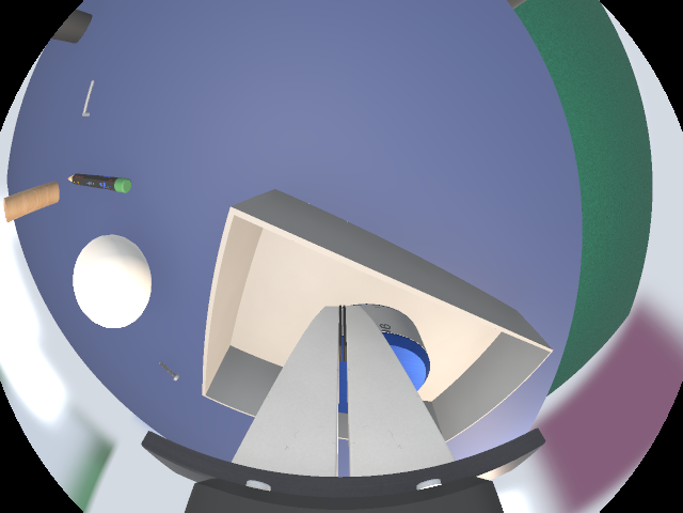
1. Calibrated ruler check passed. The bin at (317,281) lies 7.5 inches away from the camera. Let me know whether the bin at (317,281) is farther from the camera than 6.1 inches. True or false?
true
